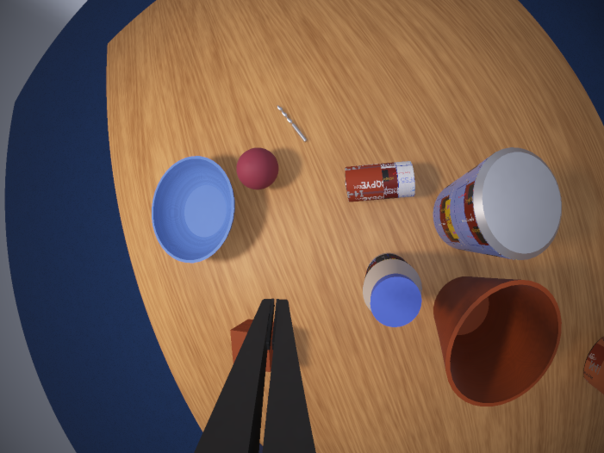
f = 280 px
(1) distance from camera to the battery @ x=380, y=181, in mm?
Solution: 228 millimetres
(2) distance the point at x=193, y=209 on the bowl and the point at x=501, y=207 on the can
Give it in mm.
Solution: 304 millimetres
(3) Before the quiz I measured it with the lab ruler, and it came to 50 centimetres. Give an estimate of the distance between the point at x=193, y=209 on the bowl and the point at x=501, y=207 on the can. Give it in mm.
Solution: 500 millimetres
